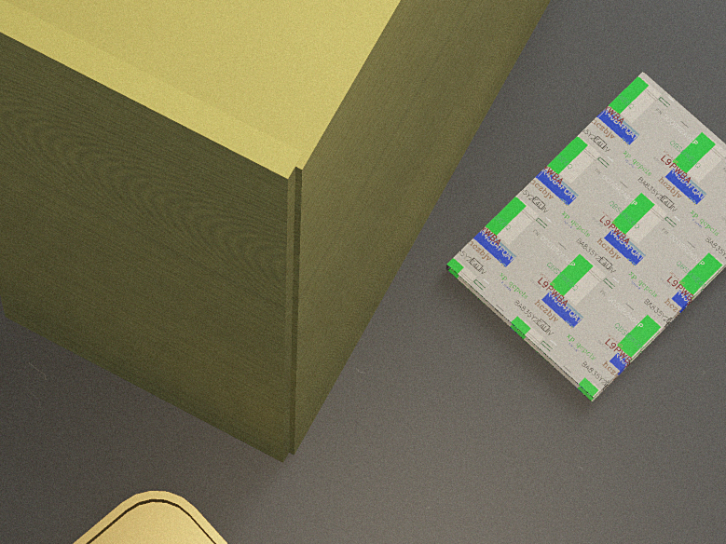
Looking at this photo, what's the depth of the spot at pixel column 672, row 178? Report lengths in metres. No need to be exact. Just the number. 2.1
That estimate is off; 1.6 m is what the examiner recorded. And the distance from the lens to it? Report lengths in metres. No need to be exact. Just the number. 1.6
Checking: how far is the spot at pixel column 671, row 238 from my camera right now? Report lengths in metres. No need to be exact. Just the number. 1.6
